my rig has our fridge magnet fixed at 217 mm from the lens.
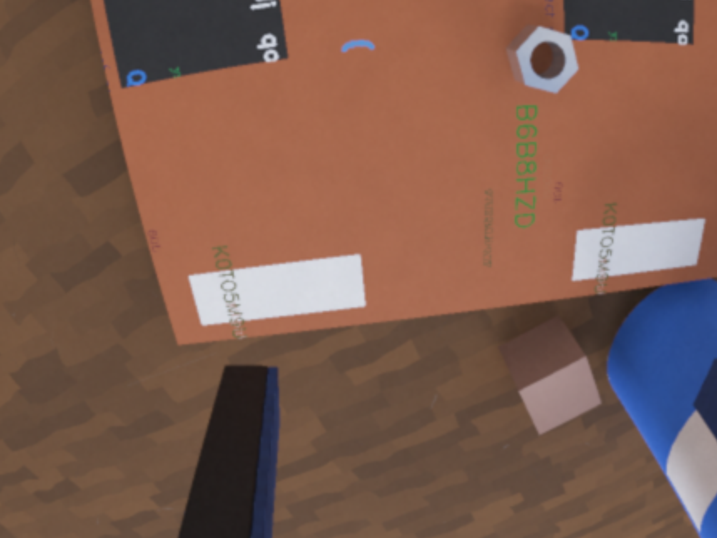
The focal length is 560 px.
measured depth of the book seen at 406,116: 147 mm
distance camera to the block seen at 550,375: 186 mm
